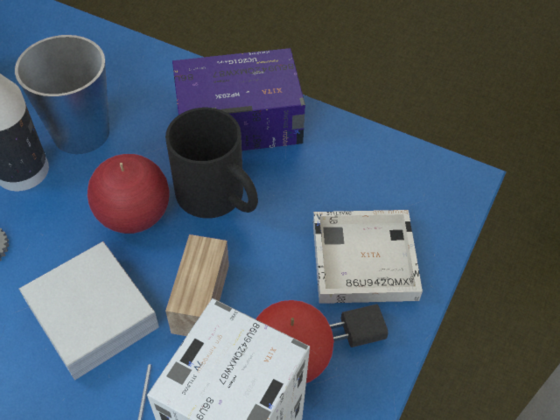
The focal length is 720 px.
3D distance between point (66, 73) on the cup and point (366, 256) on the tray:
38 cm.
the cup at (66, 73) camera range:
79 cm.
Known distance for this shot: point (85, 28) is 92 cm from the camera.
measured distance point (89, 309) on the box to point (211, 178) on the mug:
17 cm.
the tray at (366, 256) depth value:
72 cm.
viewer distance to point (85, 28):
92 cm.
